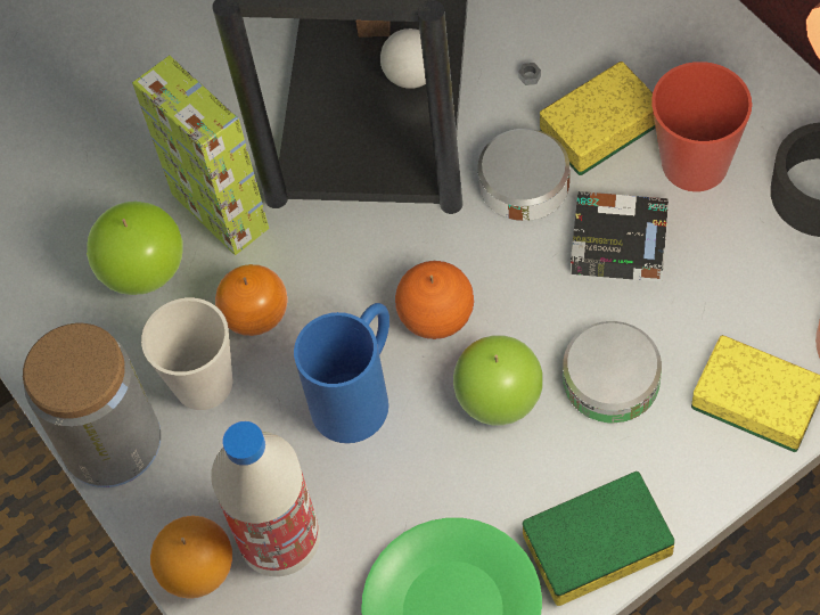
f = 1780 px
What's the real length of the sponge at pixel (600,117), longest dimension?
That's around 0.1 m.
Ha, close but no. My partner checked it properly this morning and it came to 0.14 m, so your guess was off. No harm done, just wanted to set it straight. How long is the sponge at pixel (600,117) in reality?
0.14 m, going by the figure you gave.
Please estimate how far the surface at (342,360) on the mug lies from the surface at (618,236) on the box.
It comes to 0.38 m.
